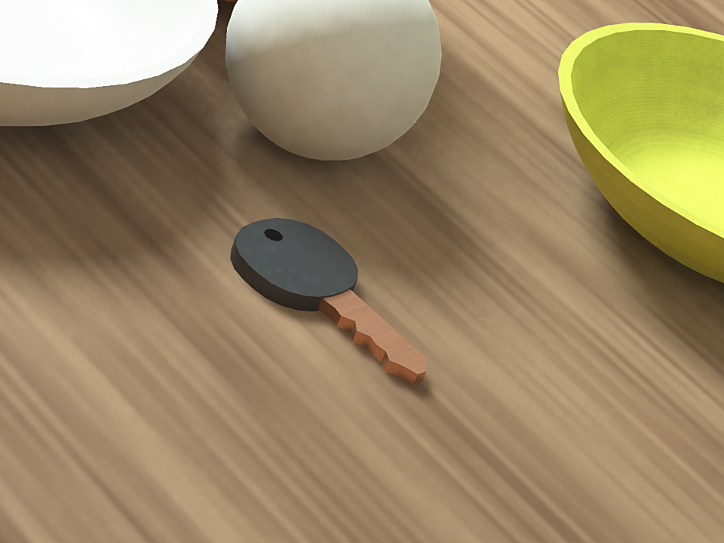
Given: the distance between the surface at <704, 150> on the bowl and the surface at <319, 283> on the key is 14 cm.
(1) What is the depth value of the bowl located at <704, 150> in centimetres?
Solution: 56
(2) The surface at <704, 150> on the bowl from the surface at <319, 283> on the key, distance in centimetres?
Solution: 14
